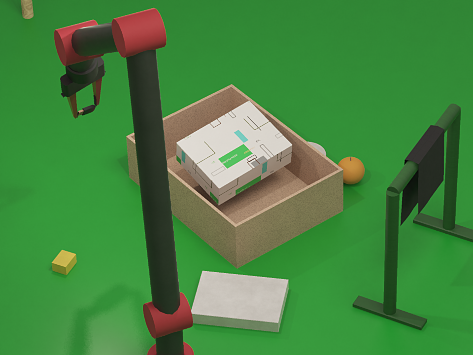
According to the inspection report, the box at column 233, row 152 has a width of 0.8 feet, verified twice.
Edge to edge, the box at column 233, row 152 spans 0.8 feet.
